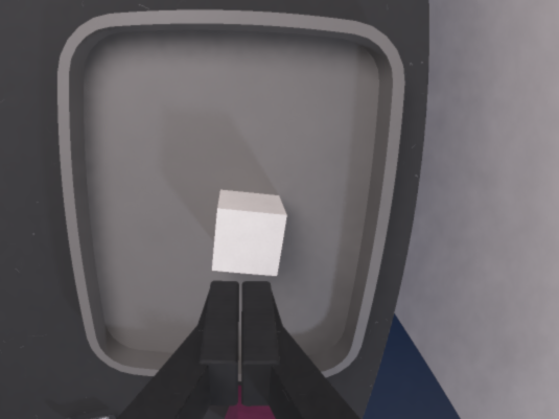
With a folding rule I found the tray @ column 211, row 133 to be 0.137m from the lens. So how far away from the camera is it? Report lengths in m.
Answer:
0.137m
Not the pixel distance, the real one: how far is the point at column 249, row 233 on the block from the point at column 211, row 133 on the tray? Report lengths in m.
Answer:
about 0.043m
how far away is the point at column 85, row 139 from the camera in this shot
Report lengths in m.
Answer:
about 0.131m
